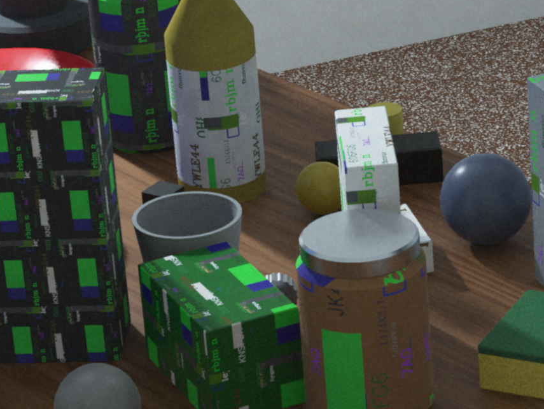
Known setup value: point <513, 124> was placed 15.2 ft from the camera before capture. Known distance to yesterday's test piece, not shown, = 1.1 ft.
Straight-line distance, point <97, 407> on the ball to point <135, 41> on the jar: 1.6 ft.
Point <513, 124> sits 15.2 ft from the camera.
